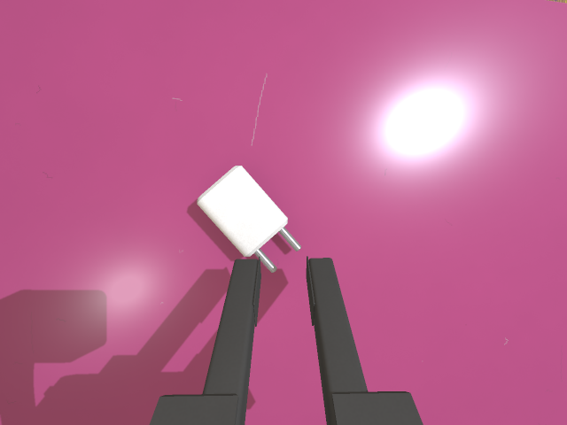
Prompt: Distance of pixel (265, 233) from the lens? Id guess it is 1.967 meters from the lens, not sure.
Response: 0.148 meters

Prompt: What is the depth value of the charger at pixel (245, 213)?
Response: 0.147 meters

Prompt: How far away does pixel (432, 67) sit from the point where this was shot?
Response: 0.169 meters

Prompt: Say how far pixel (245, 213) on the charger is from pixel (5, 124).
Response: 0.15 meters

